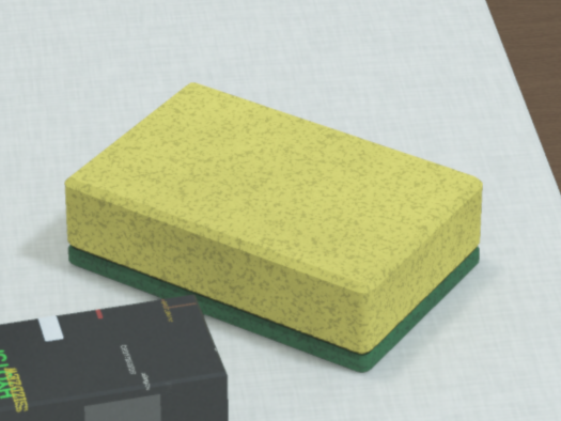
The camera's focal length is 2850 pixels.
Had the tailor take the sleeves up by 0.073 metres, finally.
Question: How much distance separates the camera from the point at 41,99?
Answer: 0.92 metres from the camera.

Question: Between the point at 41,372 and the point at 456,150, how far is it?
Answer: Approximately 0.217 metres.

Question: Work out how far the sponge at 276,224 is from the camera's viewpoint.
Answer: I'd estimate 0.806 metres.

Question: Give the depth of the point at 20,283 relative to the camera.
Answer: About 0.835 metres from the camera.

